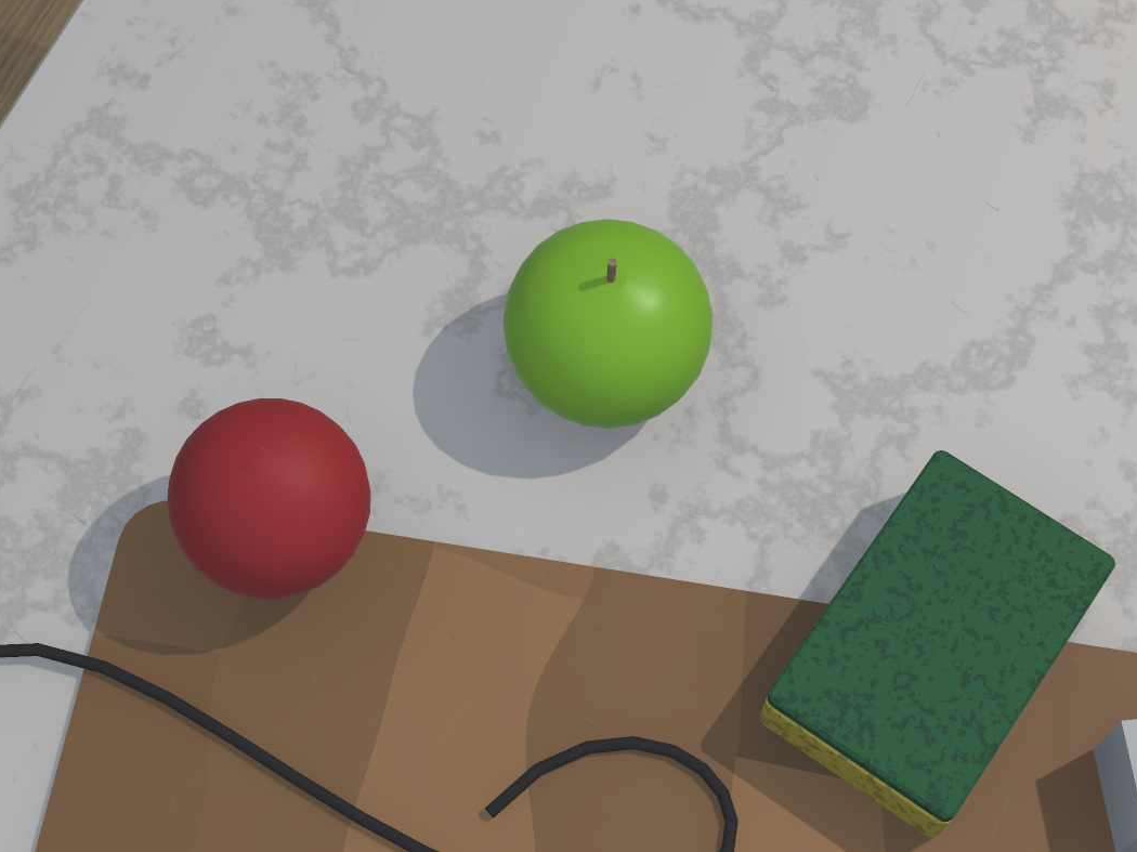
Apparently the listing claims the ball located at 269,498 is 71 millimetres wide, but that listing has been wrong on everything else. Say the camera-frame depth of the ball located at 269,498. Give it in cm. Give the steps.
Actual span ≈ 5.5 cm
Opposite edges: (178, 544), (359, 453)
Span in the image = sqrt((359 - 178)^2 + (544 - 453)^2) = 203 px
Focal length ≈ 2020 px
Distance from the camera = focal length * actual span / span in the image = 2020 * 5.5 / 203 = 54.7 cm
